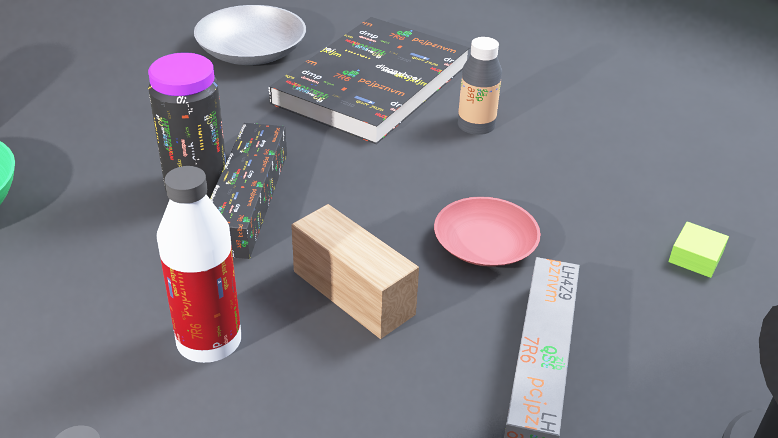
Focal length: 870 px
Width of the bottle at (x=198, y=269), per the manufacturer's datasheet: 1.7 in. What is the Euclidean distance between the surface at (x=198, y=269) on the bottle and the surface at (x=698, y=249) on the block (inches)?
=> Straight line: 14.9 in.
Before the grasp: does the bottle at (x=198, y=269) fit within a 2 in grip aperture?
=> yep
